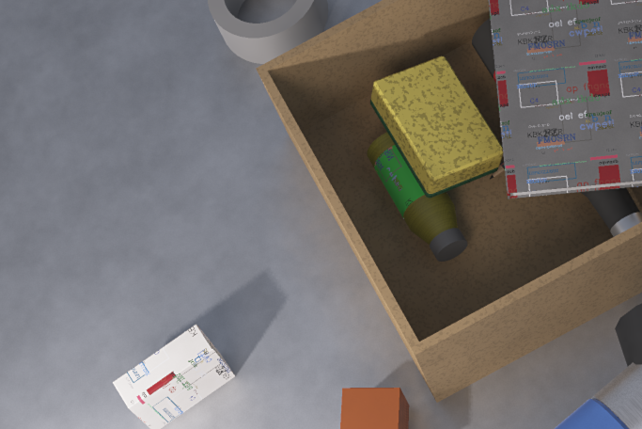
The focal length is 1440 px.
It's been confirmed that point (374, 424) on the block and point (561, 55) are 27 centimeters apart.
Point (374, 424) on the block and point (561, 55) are 27 centimeters apart.
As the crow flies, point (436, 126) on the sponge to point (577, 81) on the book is 10 centimeters.
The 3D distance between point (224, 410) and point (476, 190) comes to 23 centimeters.
